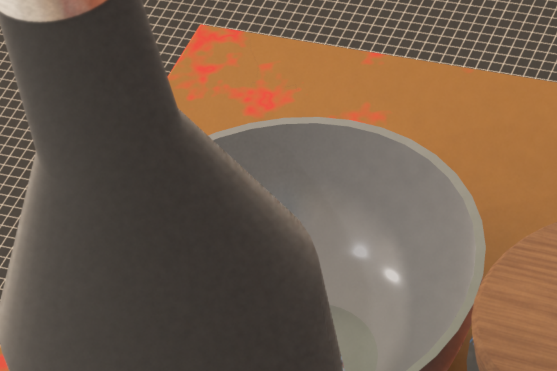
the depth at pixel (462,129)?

82.7 centimeters

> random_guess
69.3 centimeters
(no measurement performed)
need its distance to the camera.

82.7 centimeters

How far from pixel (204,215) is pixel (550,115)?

34.4 centimeters

